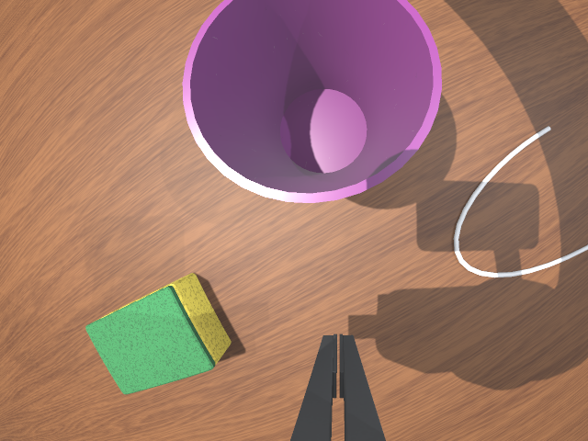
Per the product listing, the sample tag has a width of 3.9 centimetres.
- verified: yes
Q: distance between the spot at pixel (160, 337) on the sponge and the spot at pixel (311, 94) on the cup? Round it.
18 centimetres
